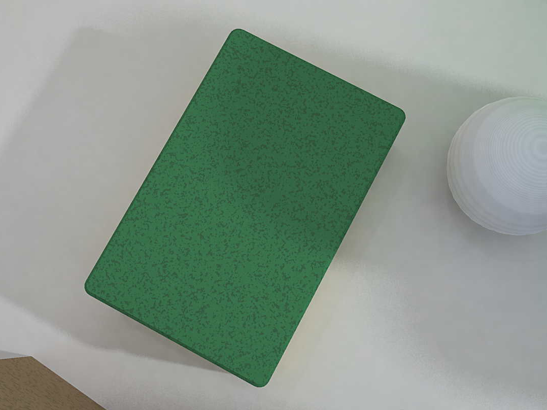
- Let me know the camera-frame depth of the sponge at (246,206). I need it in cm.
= 19.7
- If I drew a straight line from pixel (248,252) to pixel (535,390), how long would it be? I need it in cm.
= 10.5
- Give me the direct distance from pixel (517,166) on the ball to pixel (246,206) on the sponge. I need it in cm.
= 7.8
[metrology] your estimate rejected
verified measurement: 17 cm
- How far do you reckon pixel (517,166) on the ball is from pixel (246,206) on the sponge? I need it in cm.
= 17
